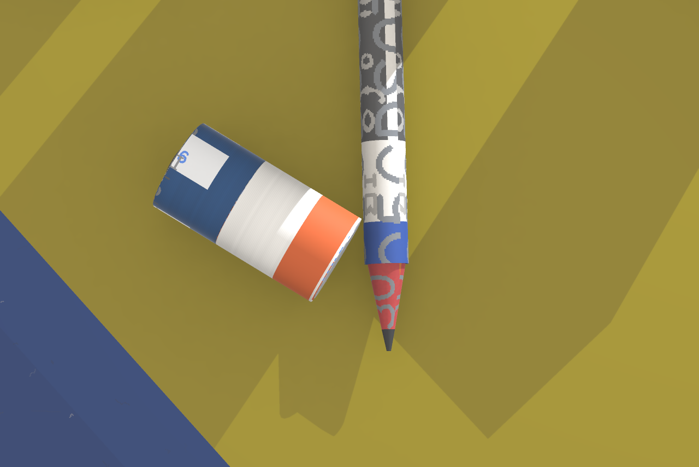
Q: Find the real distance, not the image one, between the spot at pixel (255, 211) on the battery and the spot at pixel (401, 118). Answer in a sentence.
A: The straight-line distance between the spot at pixel (255, 211) on the battery and the spot at pixel (401, 118) is 49mm.
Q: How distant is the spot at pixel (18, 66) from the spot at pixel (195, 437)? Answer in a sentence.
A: Taking depth into account, the spot at pixel (195, 437) and the spot at pixel (18, 66) are 580mm apart.
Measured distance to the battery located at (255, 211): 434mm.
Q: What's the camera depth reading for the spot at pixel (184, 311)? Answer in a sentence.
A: The z-distance from the camera to the spot at pixel (184, 311) is 458mm.
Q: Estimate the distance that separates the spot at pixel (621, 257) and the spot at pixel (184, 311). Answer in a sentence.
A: Taking depth into account, the spot at pixel (621, 257) and the spot at pixel (184, 311) are 121mm apart.
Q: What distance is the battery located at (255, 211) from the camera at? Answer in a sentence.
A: Seen from the camera, the battery located at (255, 211) lies at a depth of 434mm.
